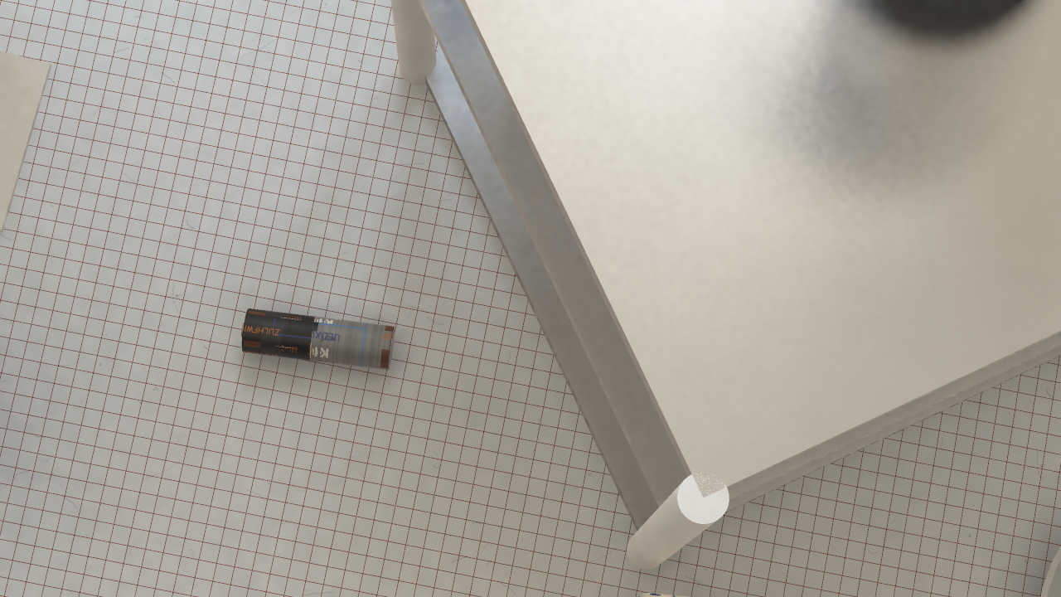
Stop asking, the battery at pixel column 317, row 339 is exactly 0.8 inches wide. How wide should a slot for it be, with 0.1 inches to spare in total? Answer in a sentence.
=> That comes to 0.9 inches.
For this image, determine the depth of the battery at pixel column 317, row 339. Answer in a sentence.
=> It's 42.4 inches away.
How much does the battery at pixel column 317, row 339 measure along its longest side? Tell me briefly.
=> 2.8 inches end to end.
